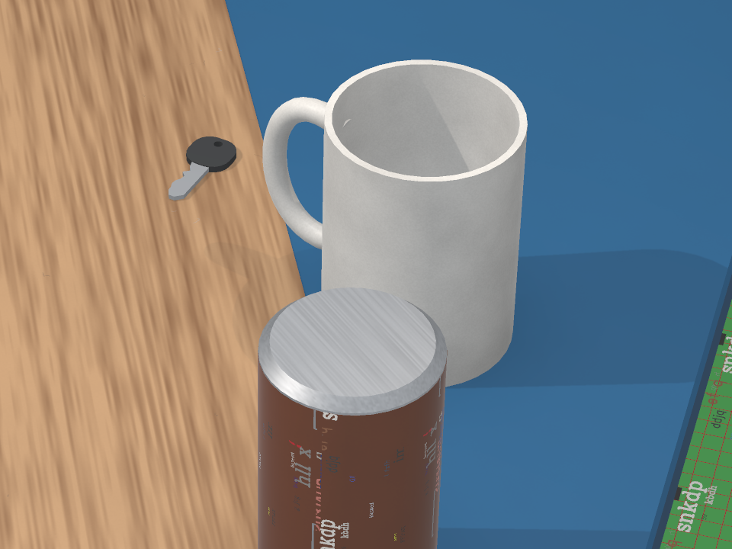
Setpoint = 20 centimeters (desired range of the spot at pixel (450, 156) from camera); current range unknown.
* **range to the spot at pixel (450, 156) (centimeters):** 123.6
